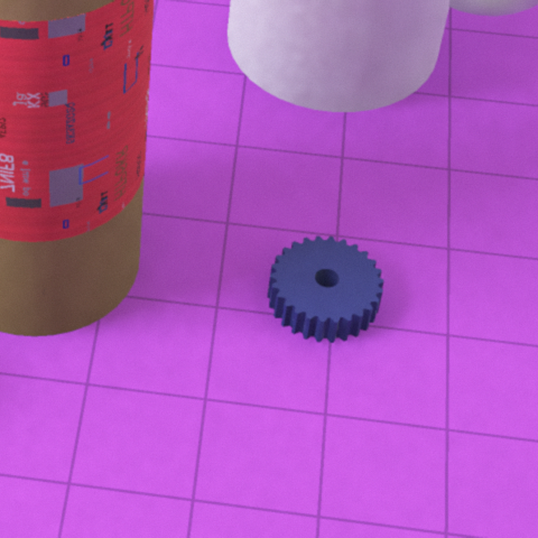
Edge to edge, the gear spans 31 millimetres.
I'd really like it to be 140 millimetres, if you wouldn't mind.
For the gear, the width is 31 millimetres.
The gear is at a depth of 459 millimetres.
